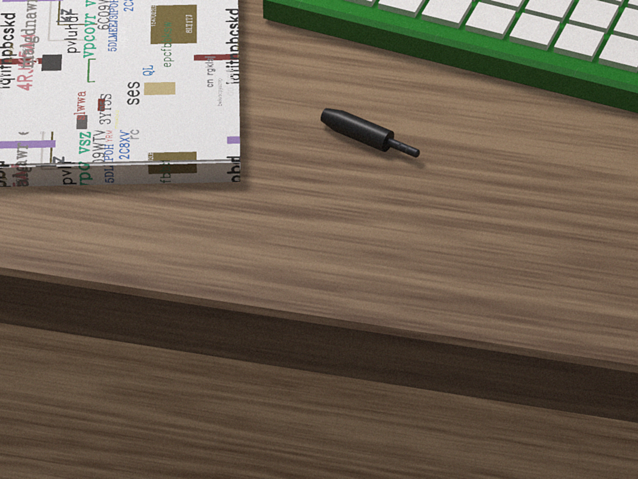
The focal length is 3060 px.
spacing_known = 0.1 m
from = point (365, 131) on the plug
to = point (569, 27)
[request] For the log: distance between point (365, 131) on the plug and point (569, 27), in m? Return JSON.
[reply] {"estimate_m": 0.1}
